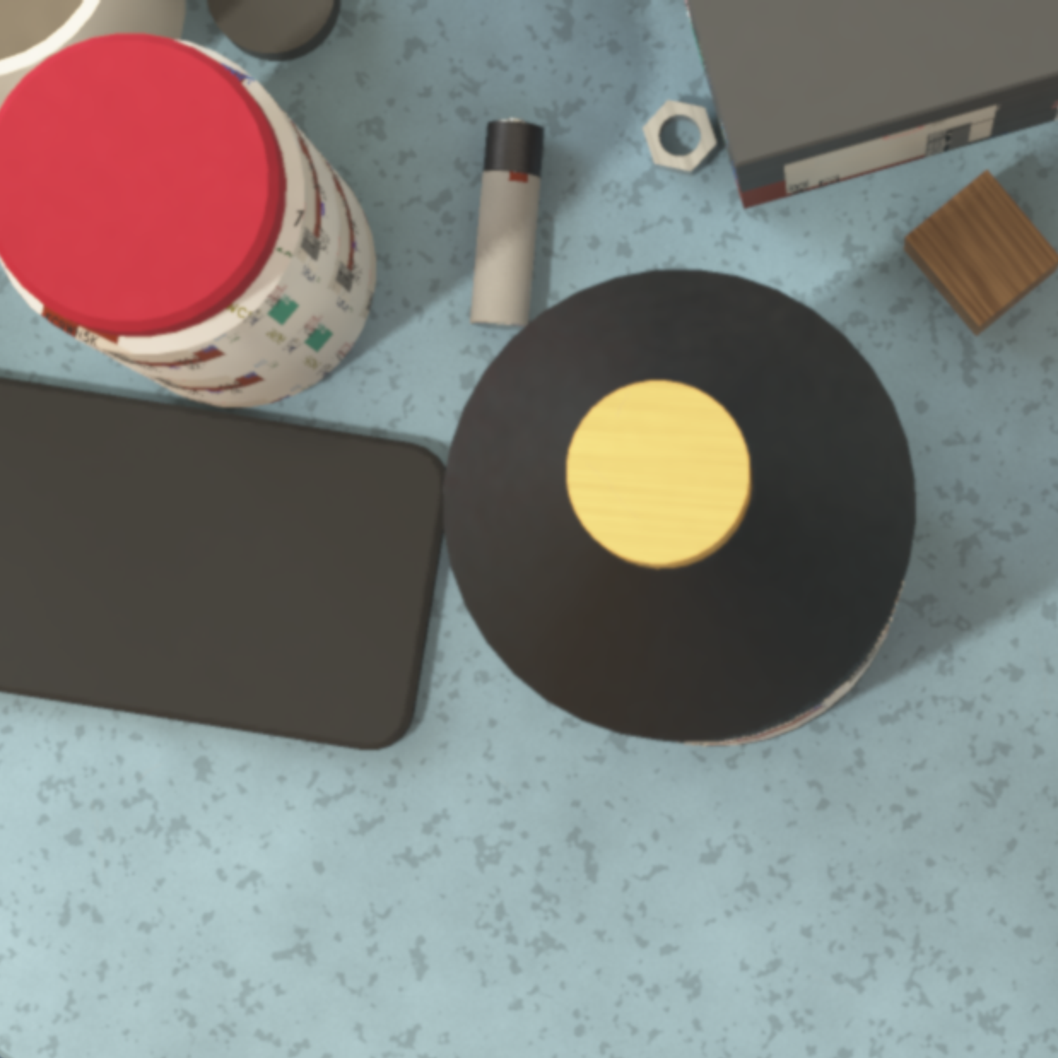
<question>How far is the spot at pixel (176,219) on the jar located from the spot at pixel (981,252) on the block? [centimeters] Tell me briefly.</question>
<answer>My estimate is 21.3 cm.</answer>
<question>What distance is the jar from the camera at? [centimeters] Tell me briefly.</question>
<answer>Approximately 77.9 cm.</answer>
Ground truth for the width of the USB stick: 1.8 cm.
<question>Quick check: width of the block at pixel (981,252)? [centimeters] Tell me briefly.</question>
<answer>2.8 cm or so.</answer>
